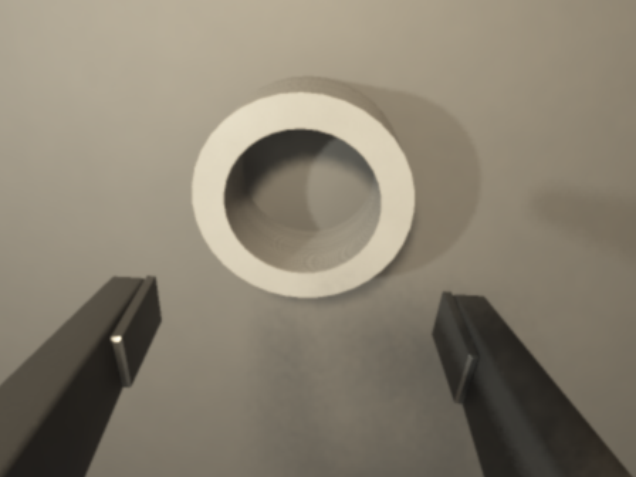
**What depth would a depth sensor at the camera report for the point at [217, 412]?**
13.9 inches

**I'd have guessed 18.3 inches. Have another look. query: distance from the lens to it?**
13.9 inches

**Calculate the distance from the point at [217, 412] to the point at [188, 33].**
10.9 inches

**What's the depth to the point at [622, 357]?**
12.1 inches

